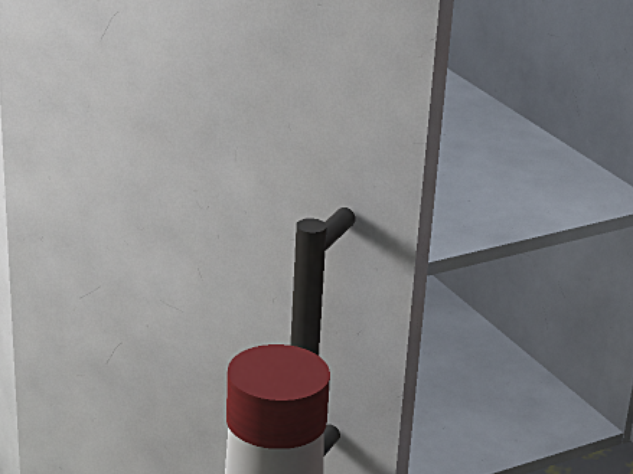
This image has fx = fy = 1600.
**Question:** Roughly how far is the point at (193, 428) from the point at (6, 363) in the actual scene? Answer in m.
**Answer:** ~0.119 metres

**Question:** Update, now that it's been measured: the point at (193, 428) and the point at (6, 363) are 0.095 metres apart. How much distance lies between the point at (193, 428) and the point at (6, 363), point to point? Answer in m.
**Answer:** 0.095 metres

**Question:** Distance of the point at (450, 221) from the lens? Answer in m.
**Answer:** ~0.689 metres

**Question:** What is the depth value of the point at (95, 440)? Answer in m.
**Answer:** ~0.563 metres

